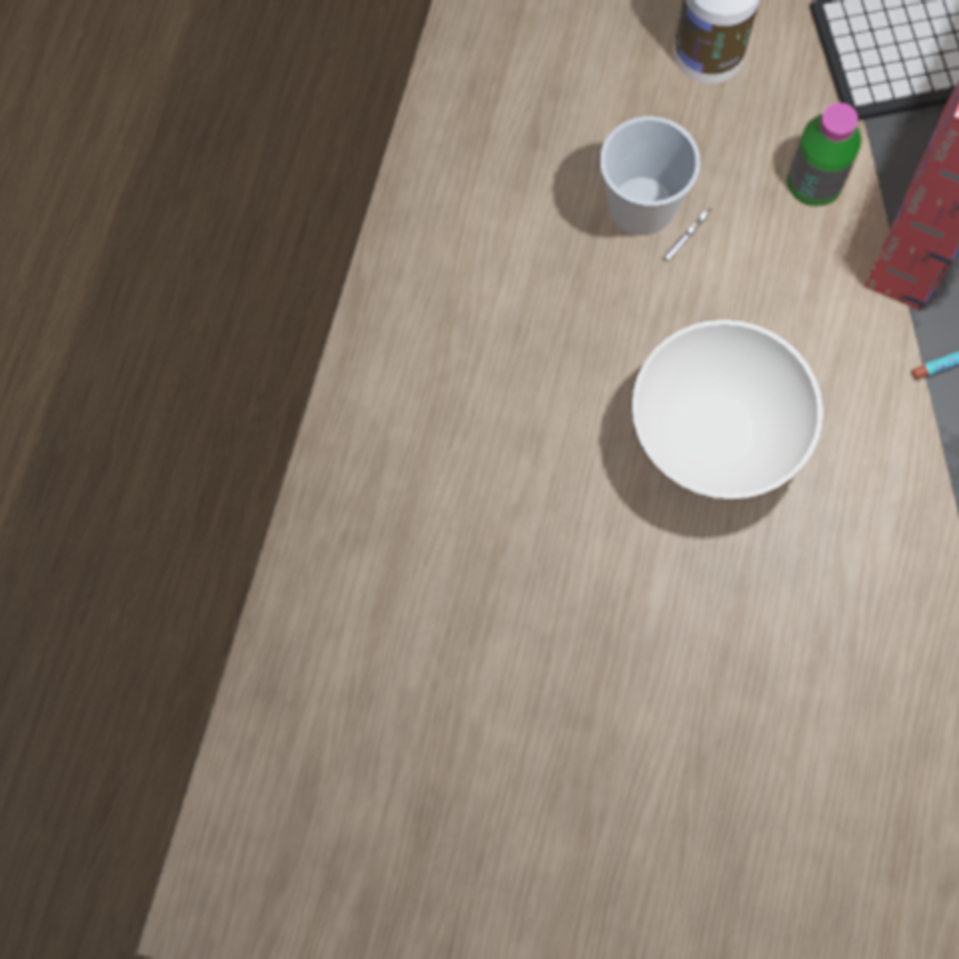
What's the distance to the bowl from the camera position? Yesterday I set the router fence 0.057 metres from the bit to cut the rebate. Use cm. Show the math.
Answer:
Actual size: about 15.9 cm
Edges: (634, 409), (820, 409)
Size in the image = 820 - 634 = 186 px
Focal length: about 1550 px
Distance from the camera = focal length * actual size / size in the image = 1550 * 15.9 / 186 = 132.5 cm
